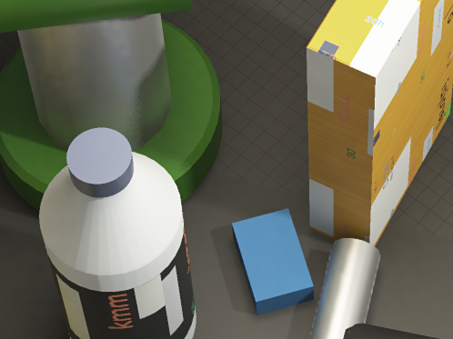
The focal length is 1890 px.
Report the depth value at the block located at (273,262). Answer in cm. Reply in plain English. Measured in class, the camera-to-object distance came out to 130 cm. That's 130 cm.
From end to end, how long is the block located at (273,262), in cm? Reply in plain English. 7 cm end to end.
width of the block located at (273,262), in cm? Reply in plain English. 4 cm wide.
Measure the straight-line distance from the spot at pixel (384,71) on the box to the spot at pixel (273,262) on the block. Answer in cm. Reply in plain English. I get 22 cm.
